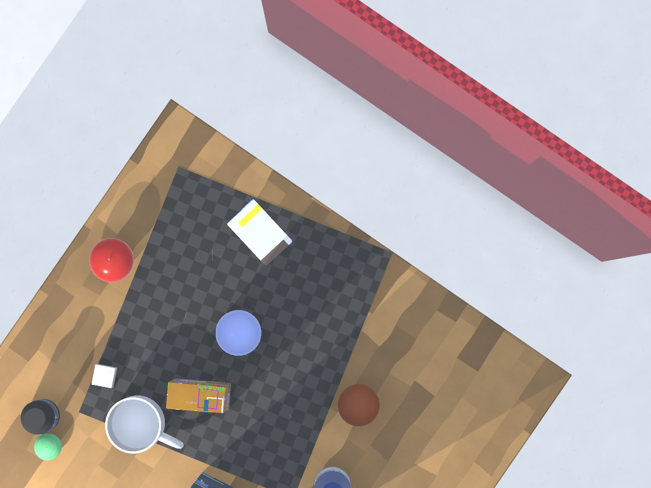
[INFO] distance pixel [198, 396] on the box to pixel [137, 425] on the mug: 0.2 m
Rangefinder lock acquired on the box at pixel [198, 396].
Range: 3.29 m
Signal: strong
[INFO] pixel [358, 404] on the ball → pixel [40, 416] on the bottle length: 0.46 m
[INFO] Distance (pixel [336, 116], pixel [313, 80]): 0.08 m
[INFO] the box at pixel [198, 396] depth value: 3.29 m
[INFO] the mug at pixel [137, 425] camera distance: 3.46 m
